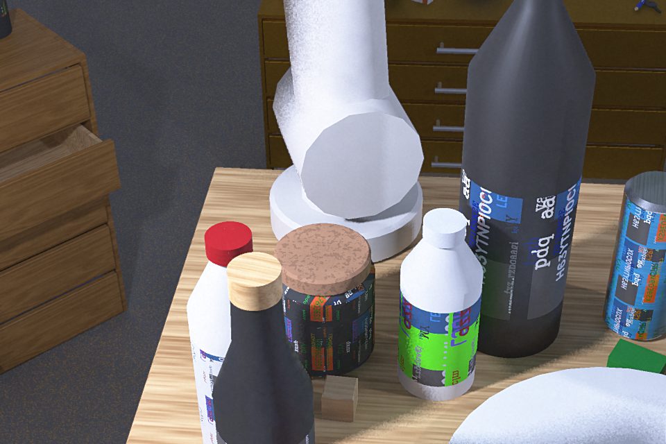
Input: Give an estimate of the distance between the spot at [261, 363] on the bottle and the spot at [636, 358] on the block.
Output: Around 36.1 cm.
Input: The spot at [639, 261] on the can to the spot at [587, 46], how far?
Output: About 155.1 cm.
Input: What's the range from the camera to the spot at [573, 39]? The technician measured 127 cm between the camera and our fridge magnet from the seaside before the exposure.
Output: The spot at [573, 39] sits about 74 cm away.
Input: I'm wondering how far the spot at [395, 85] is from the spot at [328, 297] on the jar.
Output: They're about 163.7 cm apart.
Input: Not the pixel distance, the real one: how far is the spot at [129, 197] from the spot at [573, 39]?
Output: They're about 201.7 cm apart.
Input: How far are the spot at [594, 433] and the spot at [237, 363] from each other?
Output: Straight line: 31.1 cm.
